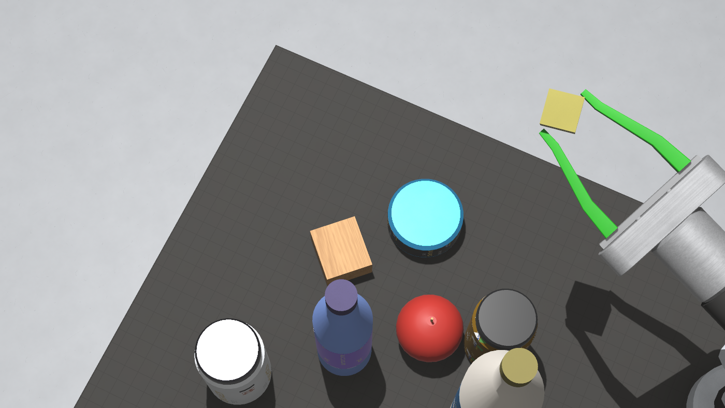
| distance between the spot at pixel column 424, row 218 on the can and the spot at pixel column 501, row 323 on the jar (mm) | 182 |
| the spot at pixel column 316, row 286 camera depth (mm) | 1279 |
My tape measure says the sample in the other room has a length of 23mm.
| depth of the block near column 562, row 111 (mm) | 966 |
